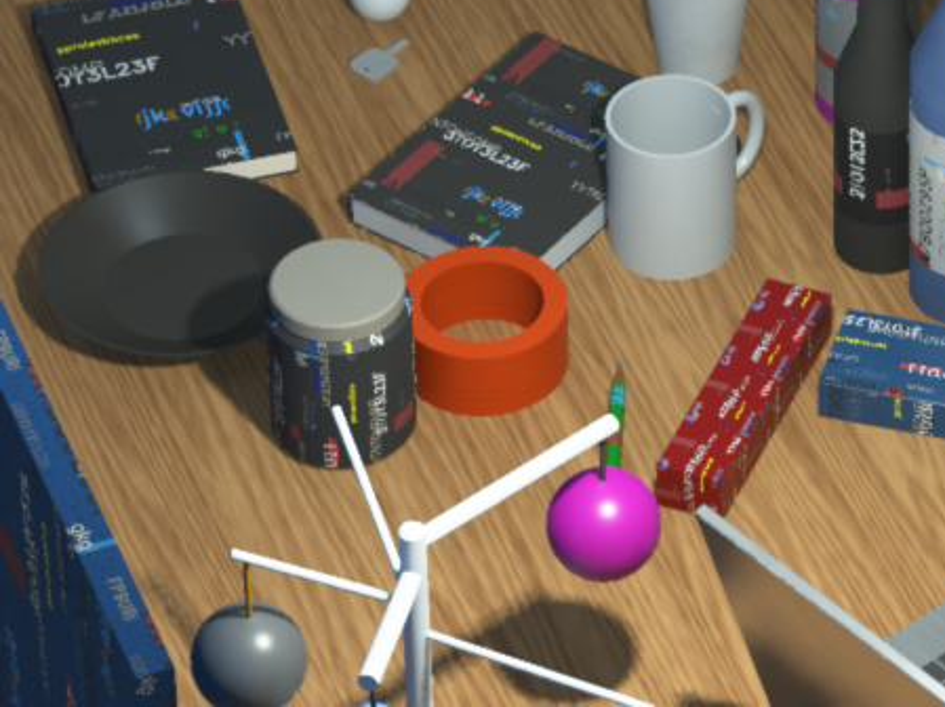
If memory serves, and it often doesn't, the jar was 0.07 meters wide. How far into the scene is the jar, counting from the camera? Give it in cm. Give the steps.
Actual size ≈ 8.7 cm
Opposite edges: (268, 356), (413, 349)
Size in pixels = √((413 - 268)² + (356 - 349)²) = 145 px
Focal length ≈ 8070 px
Depth = focal length · actual size / size in pixels = 8070 · 8.7 / 145 = 484.2 cm
